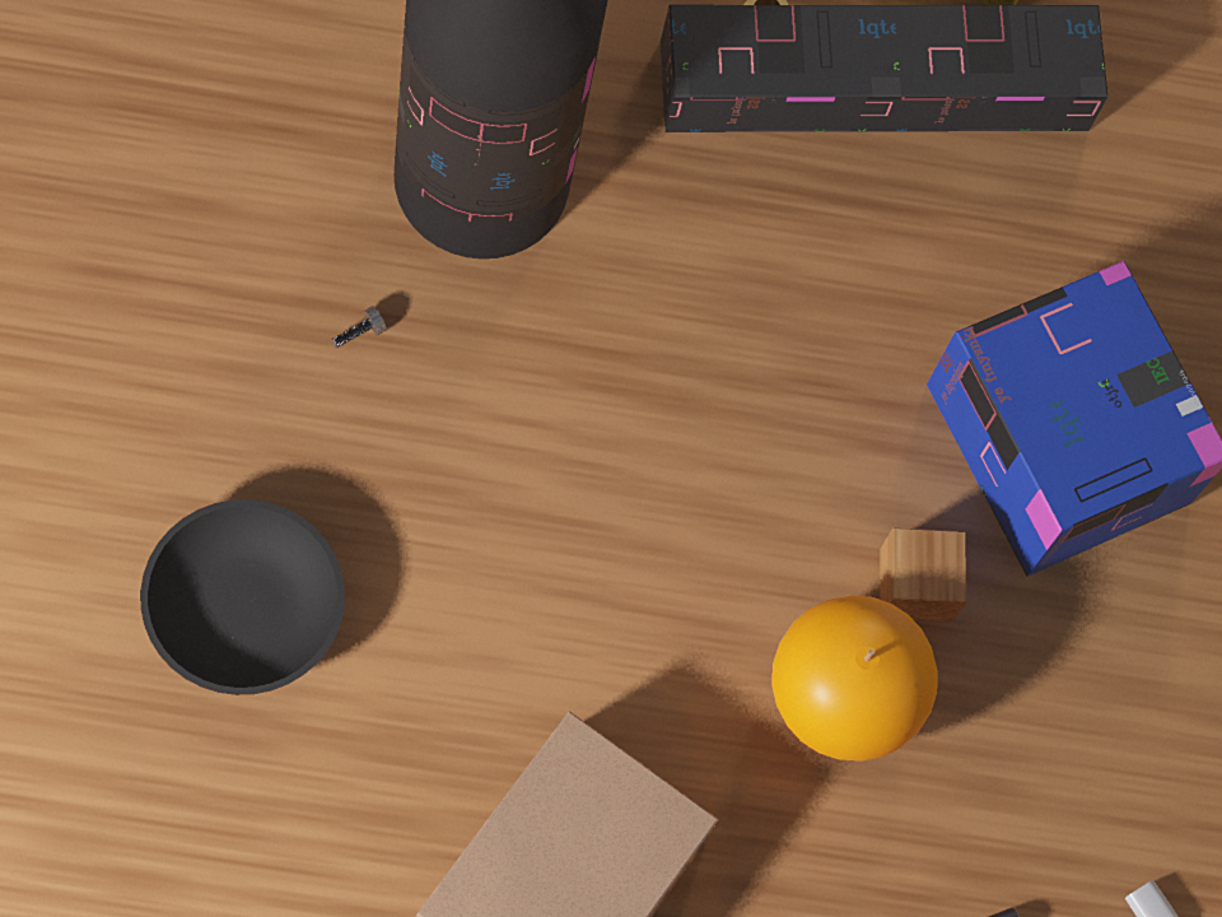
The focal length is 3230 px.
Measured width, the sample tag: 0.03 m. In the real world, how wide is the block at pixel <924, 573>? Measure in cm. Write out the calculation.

Distance: about 132.2 cm
Edge pixels: (881, 575), (965, 575)
Span in pixels = 965 - 881 = 84 px
True span = distance * span in pixels / focal length = 132.2 * 84 / 3230 = 3.4 cm
